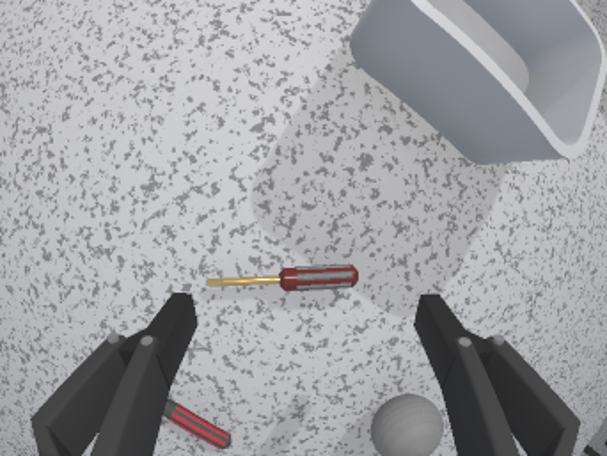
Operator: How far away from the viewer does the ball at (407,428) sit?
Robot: ~166 millimeters.
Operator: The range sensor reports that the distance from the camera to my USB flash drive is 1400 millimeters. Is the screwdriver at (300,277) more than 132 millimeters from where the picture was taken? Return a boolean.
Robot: True
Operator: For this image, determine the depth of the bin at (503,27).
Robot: ~179 millimeters.
